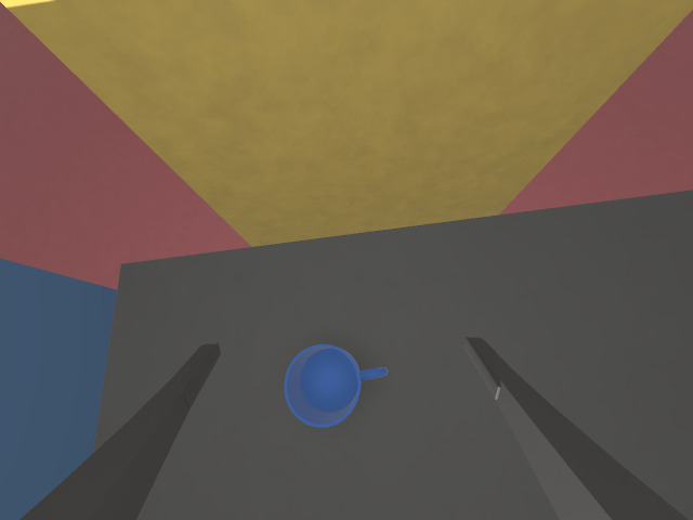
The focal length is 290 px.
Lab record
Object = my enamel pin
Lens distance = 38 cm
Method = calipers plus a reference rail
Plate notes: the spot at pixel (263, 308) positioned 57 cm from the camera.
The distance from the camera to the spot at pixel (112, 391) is 54 cm.
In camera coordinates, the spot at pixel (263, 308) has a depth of 57 cm.
